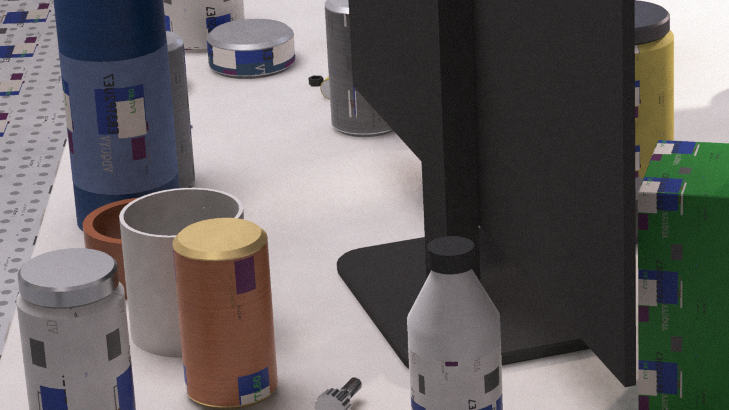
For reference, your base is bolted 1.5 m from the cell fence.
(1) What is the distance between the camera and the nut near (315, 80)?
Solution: 2.25 m
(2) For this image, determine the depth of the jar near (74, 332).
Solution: 1.51 m
